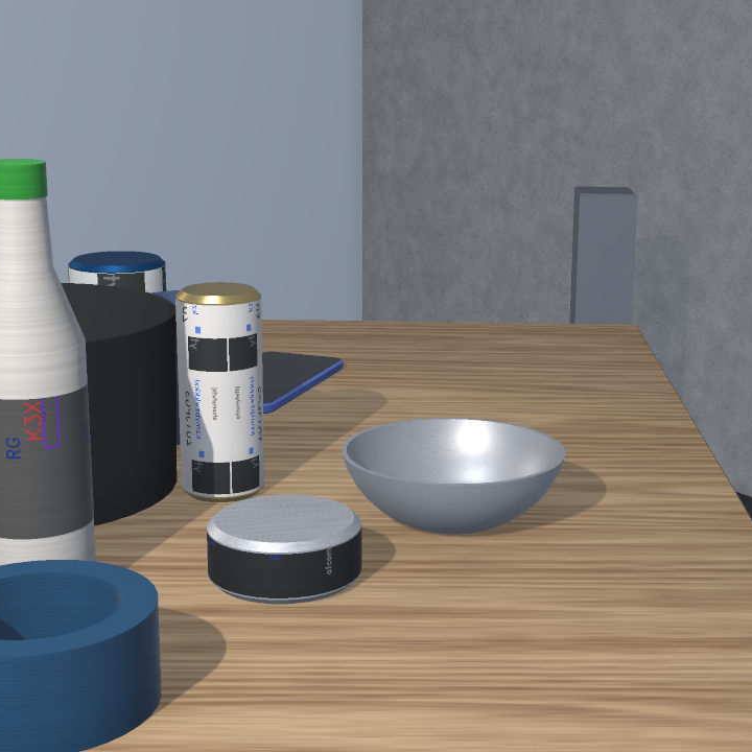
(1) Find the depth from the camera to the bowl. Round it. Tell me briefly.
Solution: Approximately 38 inches.
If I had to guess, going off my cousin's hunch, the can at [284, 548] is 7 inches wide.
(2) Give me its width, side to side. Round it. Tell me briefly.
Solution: Something like 3 inches.
